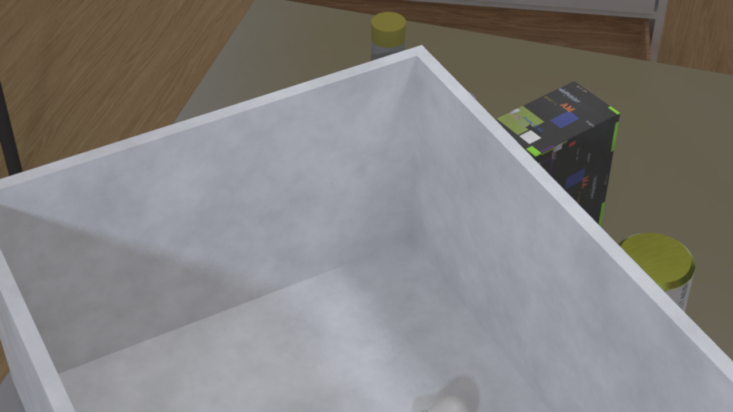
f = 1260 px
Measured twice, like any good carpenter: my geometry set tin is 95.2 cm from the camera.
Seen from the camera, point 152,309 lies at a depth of 109.6 cm.
